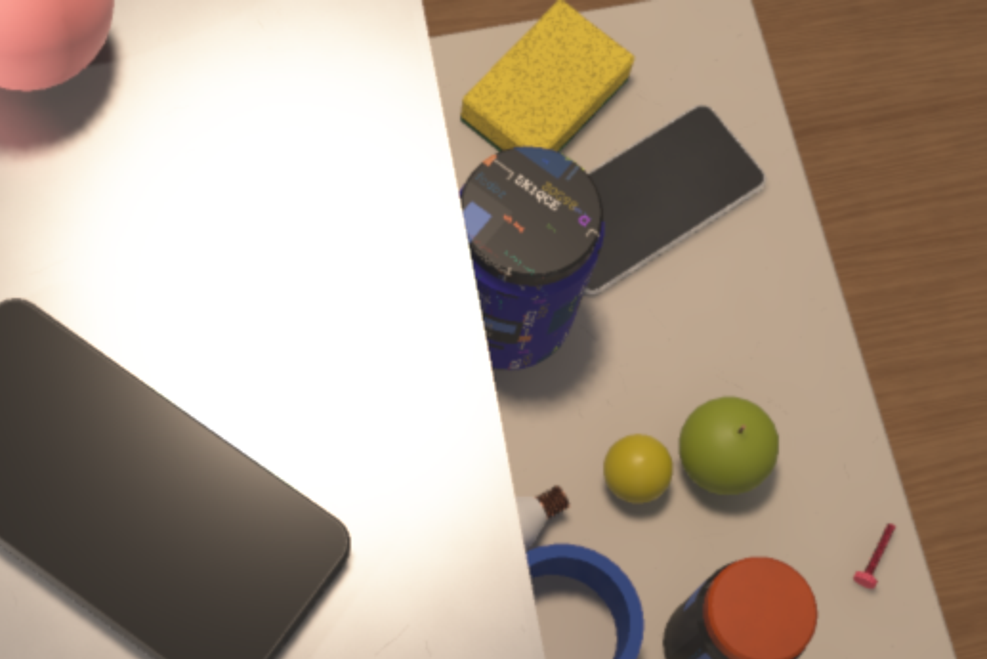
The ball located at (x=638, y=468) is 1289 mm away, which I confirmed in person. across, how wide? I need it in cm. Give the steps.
Depth = 128.9 cm (from the question)
Edges: (604, 467), (672, 467)
Span in the image = 672 − 604 = 68 px
Focal length ≈ 1570 px
True span = depth × span in the image ÷ focal length = 128.9 × 68 ÷ 1570 = 5.6 cm
